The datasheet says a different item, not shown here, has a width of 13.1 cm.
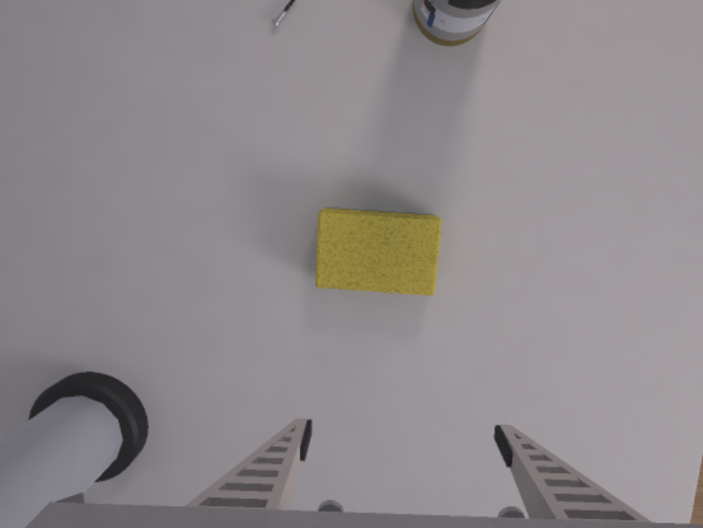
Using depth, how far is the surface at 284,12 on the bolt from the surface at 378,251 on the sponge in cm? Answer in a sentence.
A straight line from the surface at 284,12 on the bolt to the surface at 378,251 on the sponge would be 17.7 cm long.
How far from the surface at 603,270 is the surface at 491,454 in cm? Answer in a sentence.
A string stretched from the surface at 491,454 to the surface at 603,270 would measure 17.3 cm.
